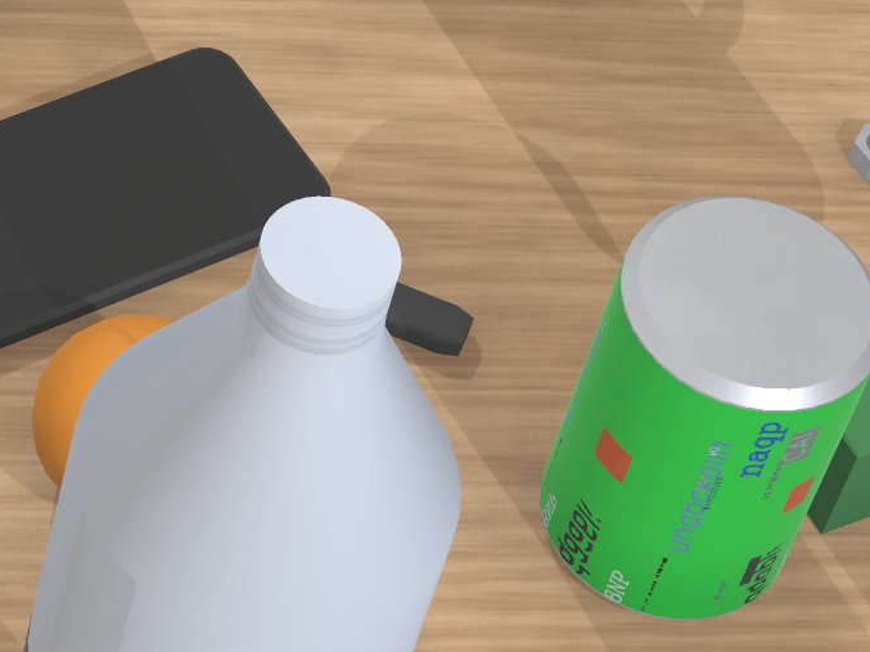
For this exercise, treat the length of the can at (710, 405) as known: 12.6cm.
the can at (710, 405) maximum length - 12.6cm
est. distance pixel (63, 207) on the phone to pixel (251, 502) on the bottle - 38cm
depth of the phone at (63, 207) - 129.9cm
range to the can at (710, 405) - 116.7cm
